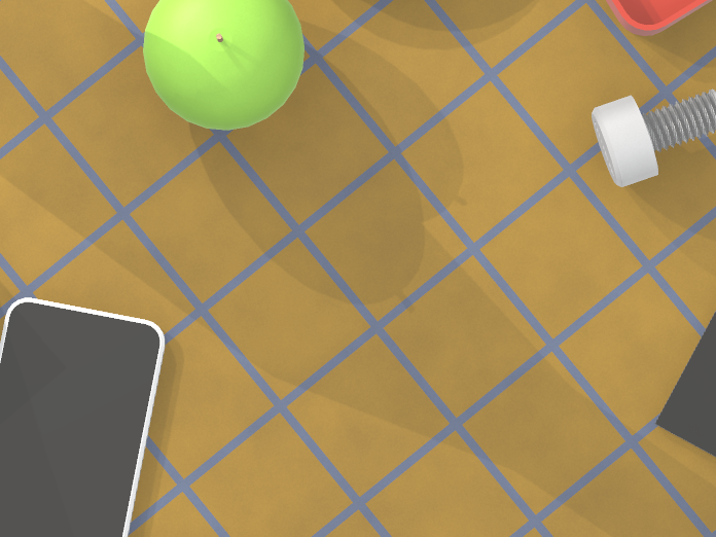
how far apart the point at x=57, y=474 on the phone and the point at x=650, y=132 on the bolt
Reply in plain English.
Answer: Straight-line distance, the point at x=57, y=474 on the phone to the point at x=650, y=132 on the bolt: 0.31 meters.
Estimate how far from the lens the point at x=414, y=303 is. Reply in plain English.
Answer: The point at x=414, y=303 is at a depth of 1.53 meters.
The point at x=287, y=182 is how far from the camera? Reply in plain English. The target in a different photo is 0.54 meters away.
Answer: In camera coordinates, the point at x=287, y=182 has a depth of 1.53 meters.
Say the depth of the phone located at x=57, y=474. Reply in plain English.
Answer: The distance from the camera to the phone located at x=57, y=474 is 1.51 meters.
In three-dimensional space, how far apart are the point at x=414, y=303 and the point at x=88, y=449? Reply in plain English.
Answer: The straight-line distance between the point at x=414, y=303 and the point at x=88, y=449 is 0.16 meters.
